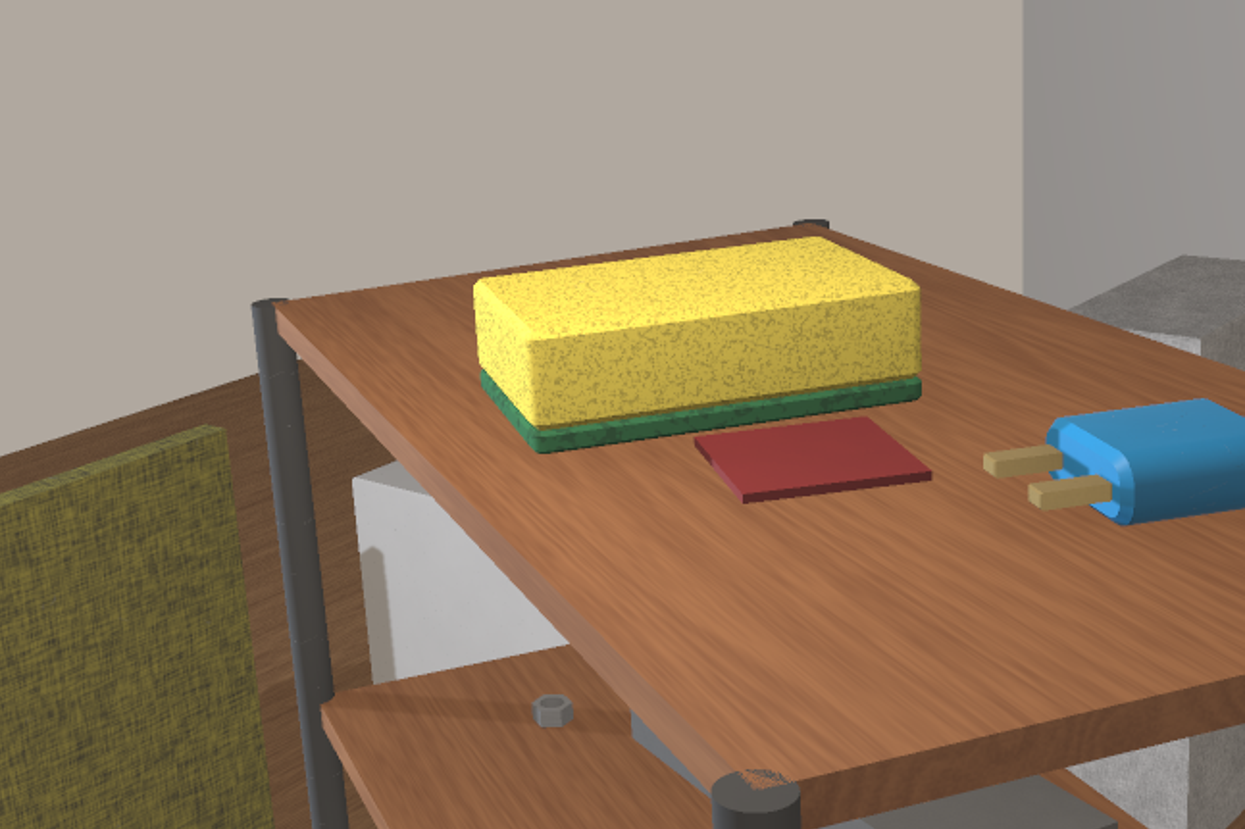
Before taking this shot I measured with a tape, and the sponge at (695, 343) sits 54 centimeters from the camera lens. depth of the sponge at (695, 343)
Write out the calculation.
Distance = 54.0 cm (given)
Answer: 54.0 cm
